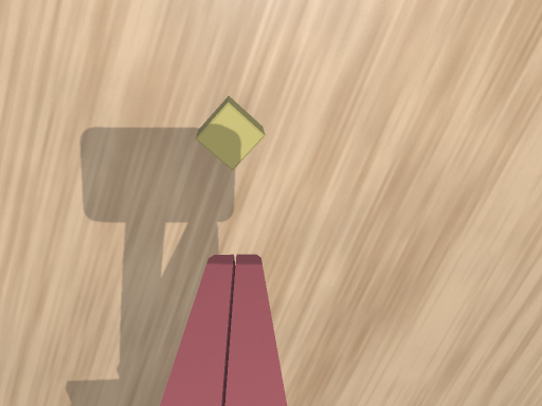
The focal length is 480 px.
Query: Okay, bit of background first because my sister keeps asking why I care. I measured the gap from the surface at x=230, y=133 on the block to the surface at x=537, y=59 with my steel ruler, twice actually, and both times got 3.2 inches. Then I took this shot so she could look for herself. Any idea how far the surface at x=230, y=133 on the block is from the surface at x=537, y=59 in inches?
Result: 3.2 inches
